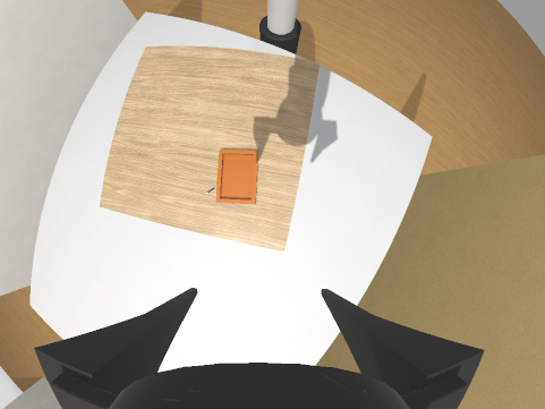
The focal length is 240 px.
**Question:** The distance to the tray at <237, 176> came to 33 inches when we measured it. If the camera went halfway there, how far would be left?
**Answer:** 16.5 inches

